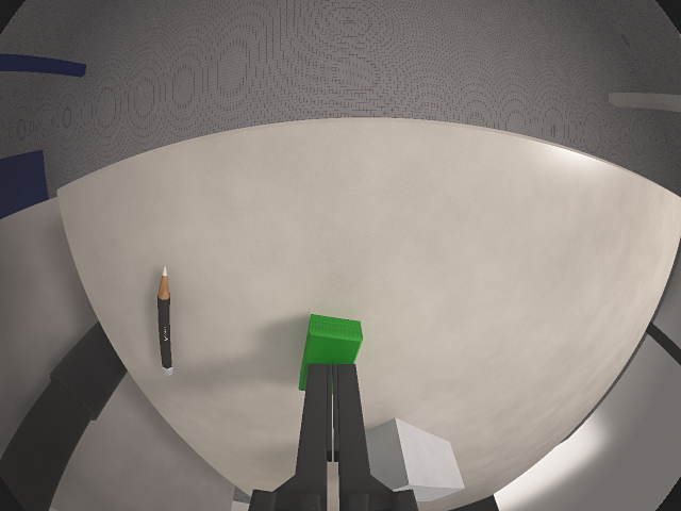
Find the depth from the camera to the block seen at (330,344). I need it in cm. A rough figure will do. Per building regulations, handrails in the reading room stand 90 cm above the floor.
11 cm
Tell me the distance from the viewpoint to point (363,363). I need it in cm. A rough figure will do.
13 cm
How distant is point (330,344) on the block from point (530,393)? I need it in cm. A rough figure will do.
22 cm
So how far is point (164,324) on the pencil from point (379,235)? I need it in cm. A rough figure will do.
12 cm
